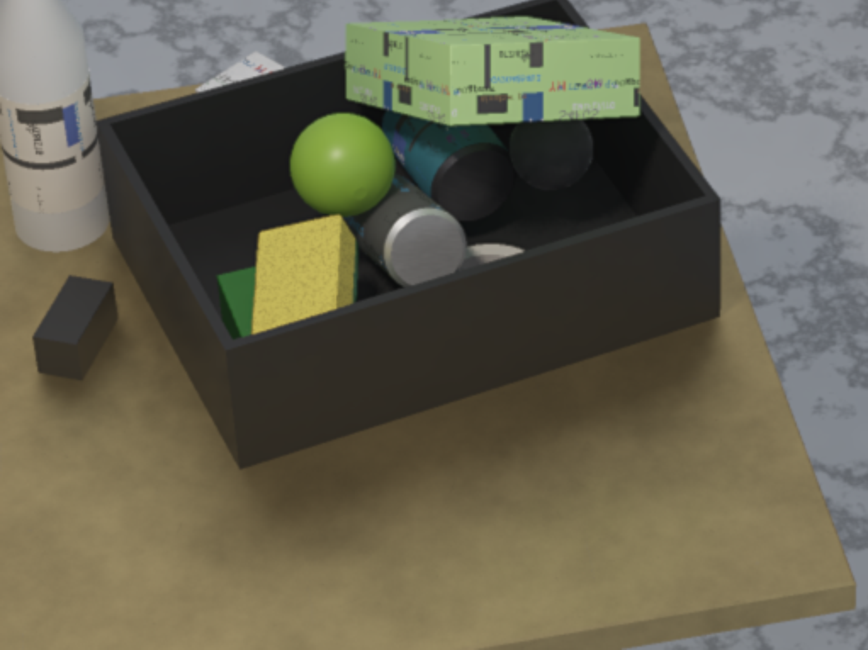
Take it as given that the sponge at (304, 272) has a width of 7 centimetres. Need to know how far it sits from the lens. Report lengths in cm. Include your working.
Actual span ≈ 7.0 cm, as given
Endpoints: (255, 283), (357, 260)
Span in the image = √((357 - 255)² + (283 - 260)²) = 105 px
Focal length ≈ 3470 px
Distance = focal length · actual span / span in the image = 3470 · 7.0 / 105 = 231.3 cm
